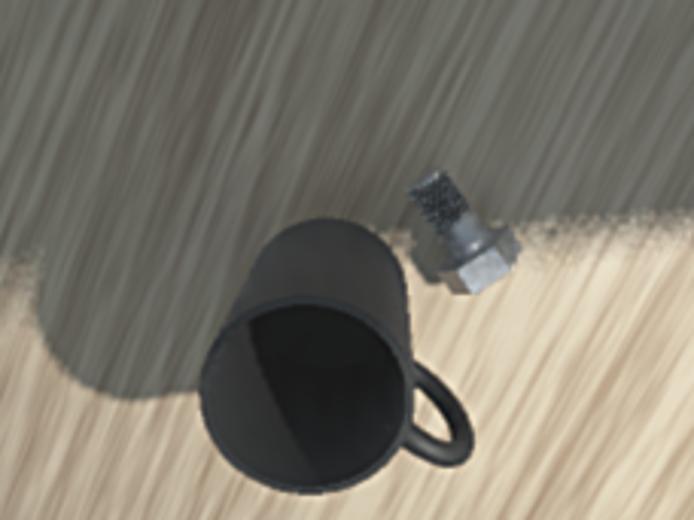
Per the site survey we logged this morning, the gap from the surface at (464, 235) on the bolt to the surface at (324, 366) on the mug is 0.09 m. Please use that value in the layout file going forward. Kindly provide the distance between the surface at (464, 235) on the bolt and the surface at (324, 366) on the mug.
0.09 m.
